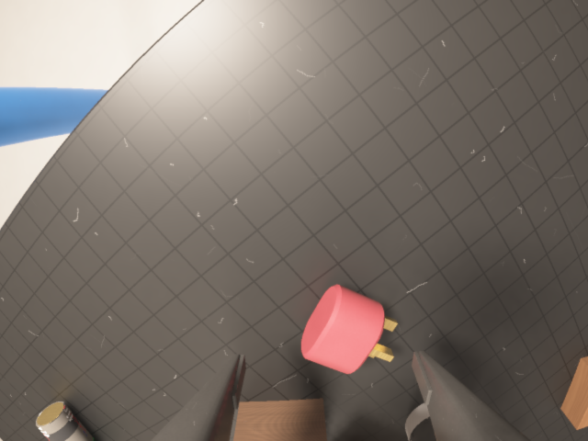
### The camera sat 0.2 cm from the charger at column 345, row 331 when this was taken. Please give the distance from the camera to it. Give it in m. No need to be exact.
Roughly 0.2 metres. The 0.2 cm figure must have the wrong number or unit.

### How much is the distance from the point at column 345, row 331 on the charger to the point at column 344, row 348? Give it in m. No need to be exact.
I get 0.01 metres.

